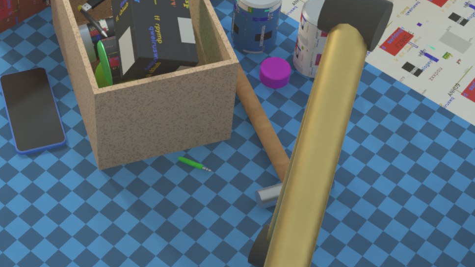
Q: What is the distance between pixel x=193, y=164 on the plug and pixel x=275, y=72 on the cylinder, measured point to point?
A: 0.21 meters.
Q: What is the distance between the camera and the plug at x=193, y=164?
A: 1.34 meters.
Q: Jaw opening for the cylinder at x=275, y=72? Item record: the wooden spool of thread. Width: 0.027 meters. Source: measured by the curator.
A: 0.05 meters.
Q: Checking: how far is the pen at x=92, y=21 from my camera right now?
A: 1.41 meters.
